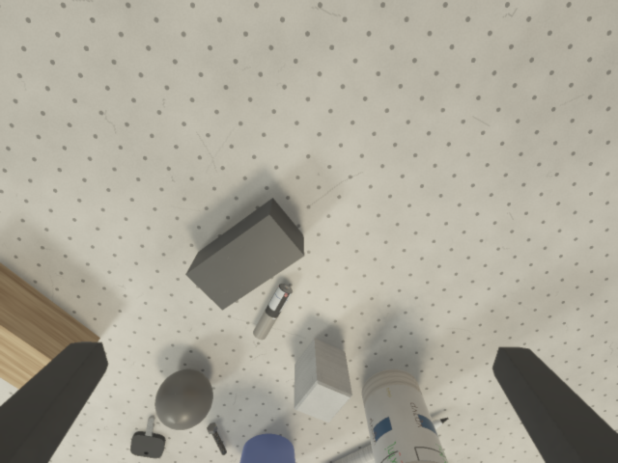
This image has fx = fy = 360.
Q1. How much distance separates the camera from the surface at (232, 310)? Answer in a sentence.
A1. The depth at the surface at (232, 310) is 0.254 meters.

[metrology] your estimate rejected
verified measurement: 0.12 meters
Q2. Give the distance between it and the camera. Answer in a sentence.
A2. The depth at the surface at (232, 310) is 0.12 meters.

